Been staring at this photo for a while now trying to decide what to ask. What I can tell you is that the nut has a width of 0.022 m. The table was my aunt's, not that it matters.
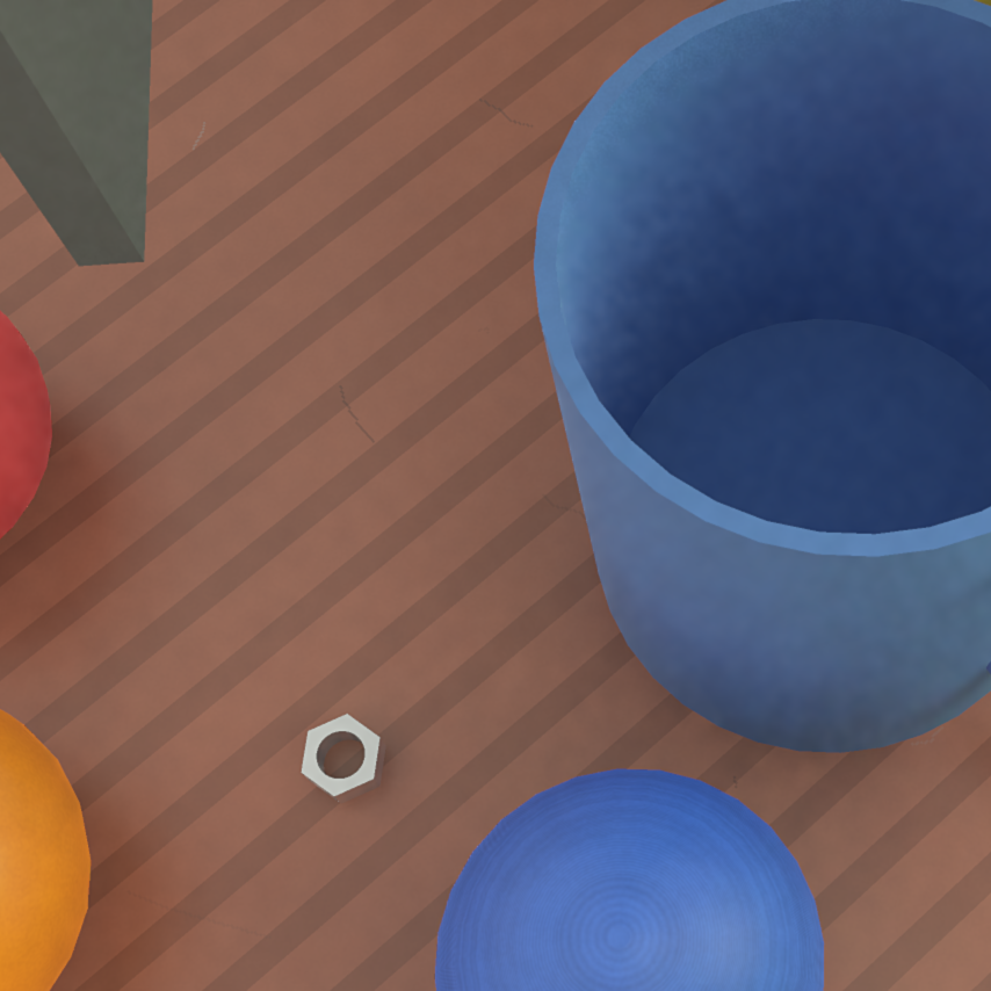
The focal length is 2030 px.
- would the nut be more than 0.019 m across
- Yes
